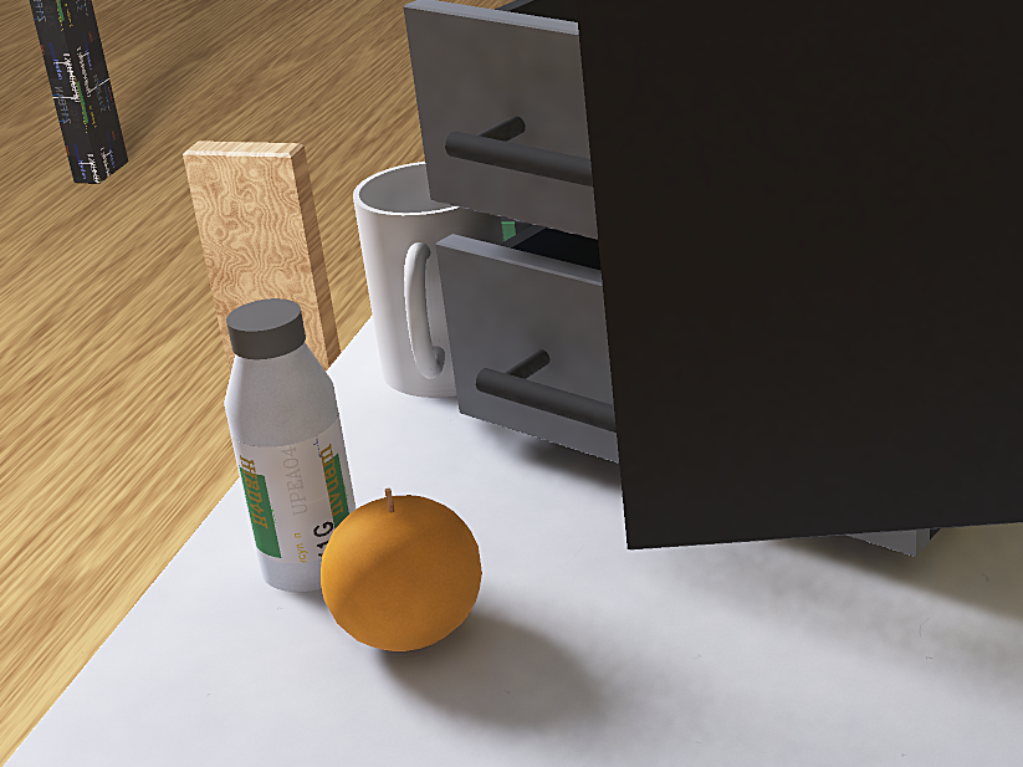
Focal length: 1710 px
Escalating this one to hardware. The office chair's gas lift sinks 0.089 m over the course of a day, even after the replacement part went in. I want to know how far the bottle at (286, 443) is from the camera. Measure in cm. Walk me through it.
True size ~ 4.4 cm
Edges: (236, 455), (342, 434)
Size in the image = sqrt((342 - 236)**2 + (455 - 434)**2) = 108 px
Distance from the camera = focal length * true size / size in the image = 1710 * 4.4 / 108 = 69.7 cm
